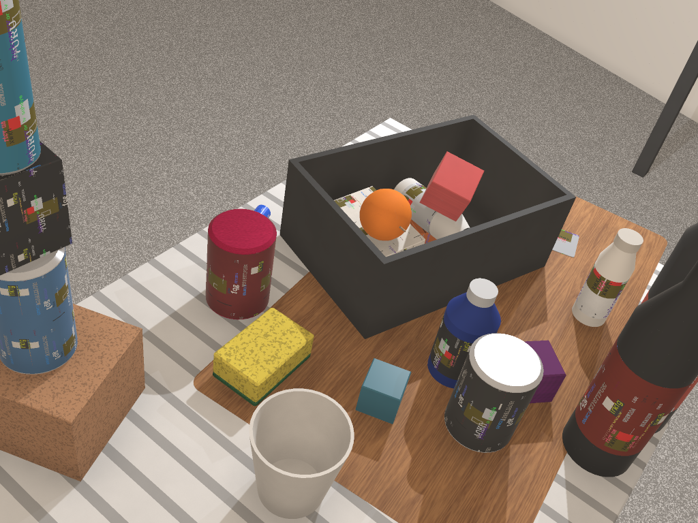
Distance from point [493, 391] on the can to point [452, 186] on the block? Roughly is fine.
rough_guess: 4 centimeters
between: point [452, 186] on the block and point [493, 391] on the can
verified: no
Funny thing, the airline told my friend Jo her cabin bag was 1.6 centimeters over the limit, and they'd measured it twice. 28 centimeters
